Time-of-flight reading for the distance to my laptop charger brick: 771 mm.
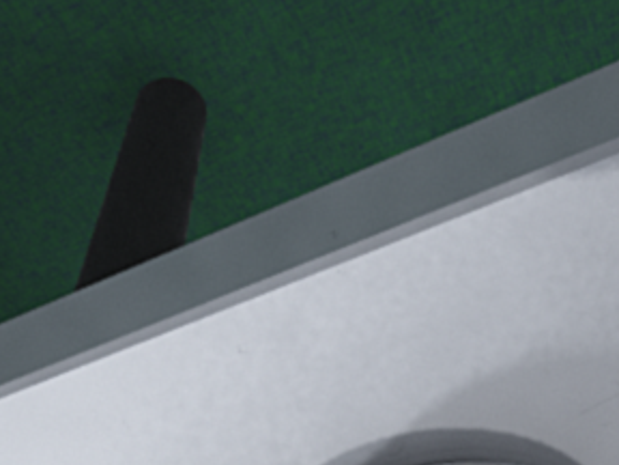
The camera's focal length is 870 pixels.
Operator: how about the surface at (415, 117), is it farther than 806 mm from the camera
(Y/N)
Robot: Y
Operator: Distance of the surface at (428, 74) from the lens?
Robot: 1072 mm
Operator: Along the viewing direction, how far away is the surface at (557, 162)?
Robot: 164 mm
